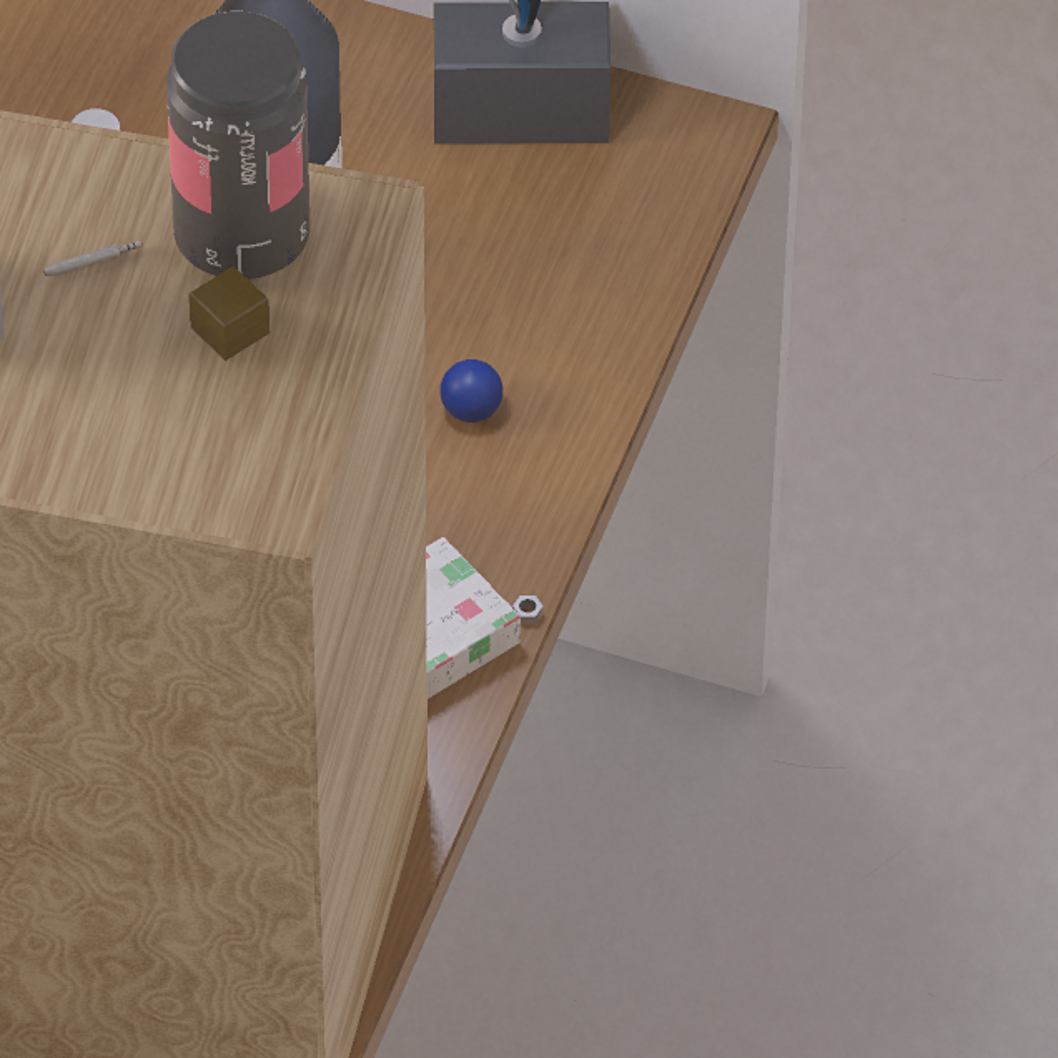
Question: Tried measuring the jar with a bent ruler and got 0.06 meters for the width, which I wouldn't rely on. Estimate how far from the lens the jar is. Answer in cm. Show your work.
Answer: Physical size ≈ 7.2 cm
Opposite edges: (170, 147), (306, 143)
Apparent size = √((306 - 170)² + (147 - 143)²) = 136 px
Focal length ≈ 6980 px
Depth = focal length · physical size / apparent size = 6980 · 7.2 / 136 = 369.5 cm
